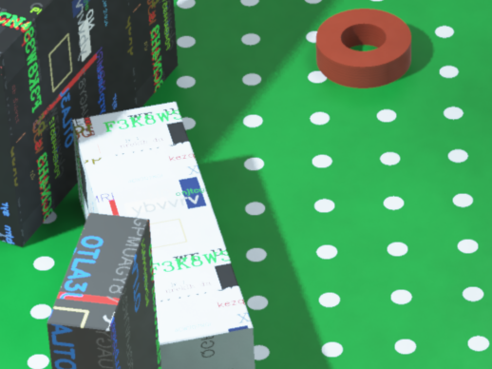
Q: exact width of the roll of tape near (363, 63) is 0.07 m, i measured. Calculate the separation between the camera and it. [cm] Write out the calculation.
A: Actual size = 7.0 cm (given)
Edge pixels: (316, 48), (410, 48)
Size in pixels = 410 − 316 = 94 px
Focal length ≈ 2970 px
Depth = focal length × actual size ÷ size in pixels = 2970 × 7.0 ÷ 94 = 221.2 cm
